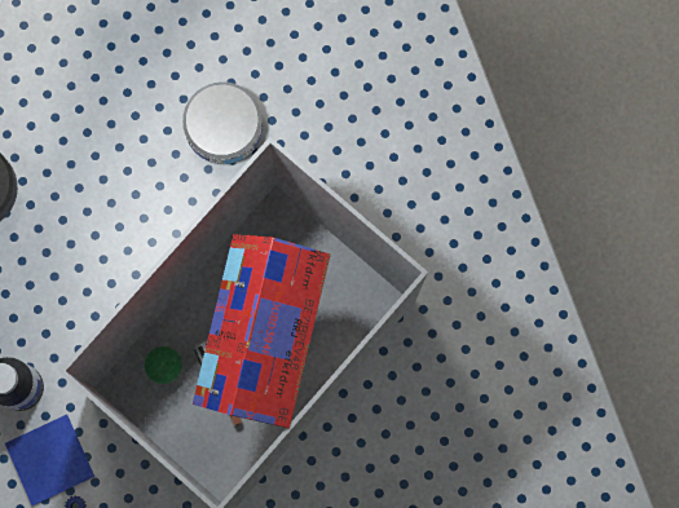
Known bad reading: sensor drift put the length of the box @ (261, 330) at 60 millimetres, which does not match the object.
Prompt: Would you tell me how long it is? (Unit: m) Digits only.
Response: 0.17

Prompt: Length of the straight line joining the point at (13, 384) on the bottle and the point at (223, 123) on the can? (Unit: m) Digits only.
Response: 0.36

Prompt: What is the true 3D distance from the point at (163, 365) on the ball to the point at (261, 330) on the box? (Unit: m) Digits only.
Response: 0.24

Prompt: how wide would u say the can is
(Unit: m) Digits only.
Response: 0.08

